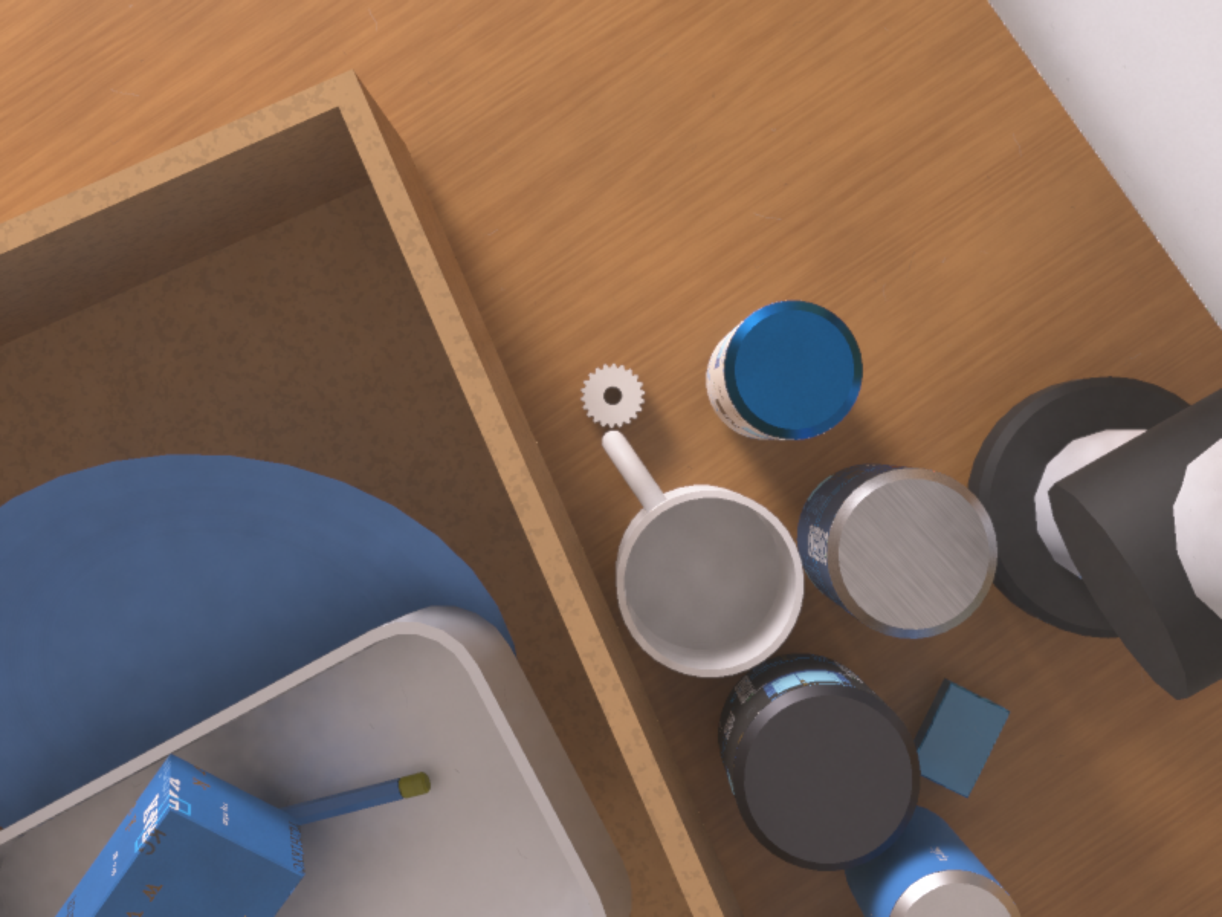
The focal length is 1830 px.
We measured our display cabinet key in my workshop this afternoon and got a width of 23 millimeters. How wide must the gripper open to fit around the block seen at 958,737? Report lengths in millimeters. roughly 32 millimeters
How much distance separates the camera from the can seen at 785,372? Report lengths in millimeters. roughly 689 millimeters
